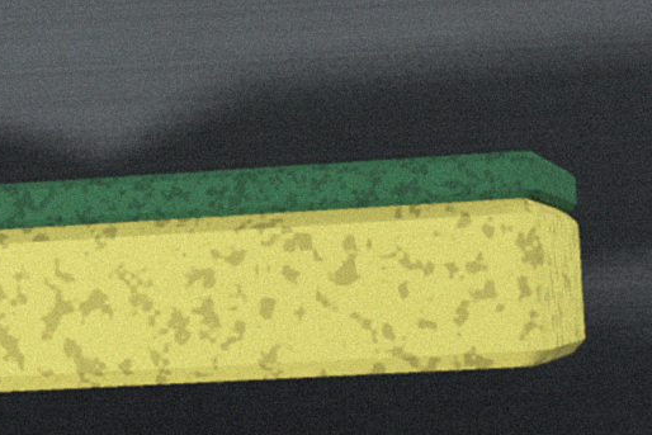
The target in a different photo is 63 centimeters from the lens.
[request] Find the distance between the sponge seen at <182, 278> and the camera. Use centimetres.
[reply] 33.1 centimeters
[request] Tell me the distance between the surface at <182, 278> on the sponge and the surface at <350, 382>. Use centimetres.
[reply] 14.7 centimeters
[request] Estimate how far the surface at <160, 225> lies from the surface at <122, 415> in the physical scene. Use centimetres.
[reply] 14.4 centimeters
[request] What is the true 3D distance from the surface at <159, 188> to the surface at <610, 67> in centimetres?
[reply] 13.4 centimeters
